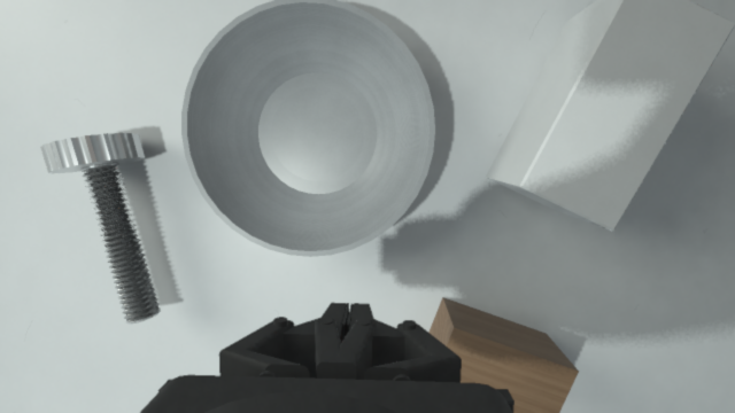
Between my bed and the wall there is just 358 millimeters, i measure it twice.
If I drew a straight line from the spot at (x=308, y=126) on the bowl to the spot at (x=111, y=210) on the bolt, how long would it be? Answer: It comes to 123 millimeters.
